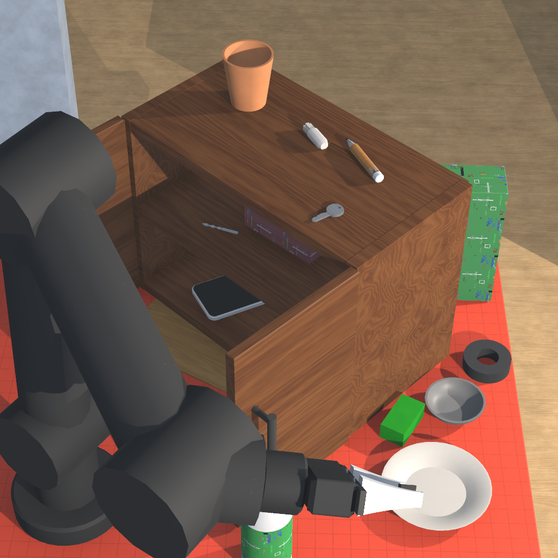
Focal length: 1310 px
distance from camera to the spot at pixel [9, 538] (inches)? 64.2
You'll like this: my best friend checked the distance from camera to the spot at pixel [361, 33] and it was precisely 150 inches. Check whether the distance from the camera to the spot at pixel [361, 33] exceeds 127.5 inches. yes
